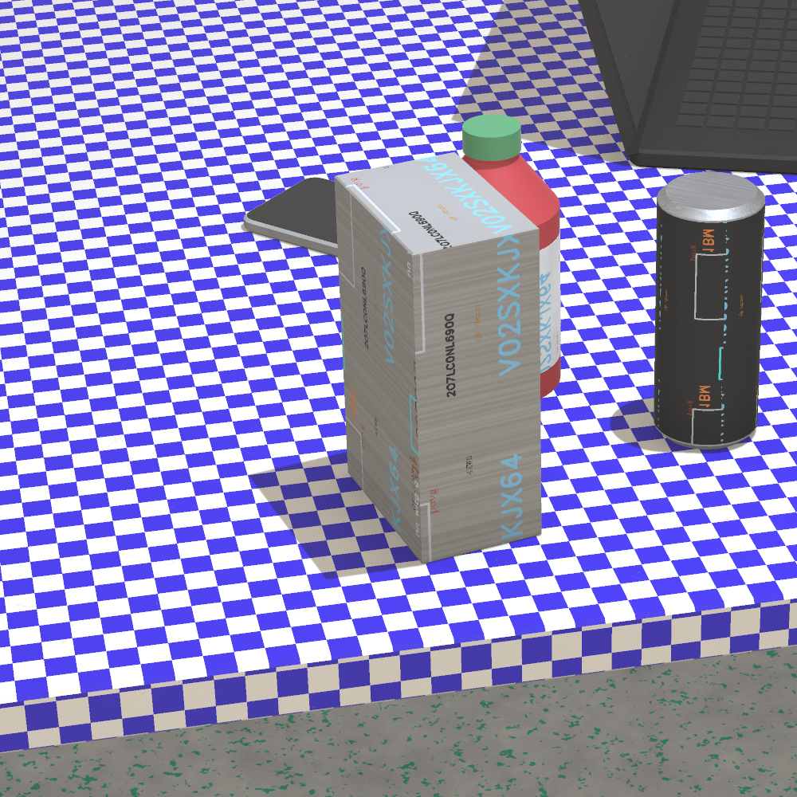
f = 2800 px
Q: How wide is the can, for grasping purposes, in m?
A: 0.05
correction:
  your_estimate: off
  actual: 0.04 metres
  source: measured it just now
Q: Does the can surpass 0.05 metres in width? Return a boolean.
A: false
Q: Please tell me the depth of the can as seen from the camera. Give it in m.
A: 1.06
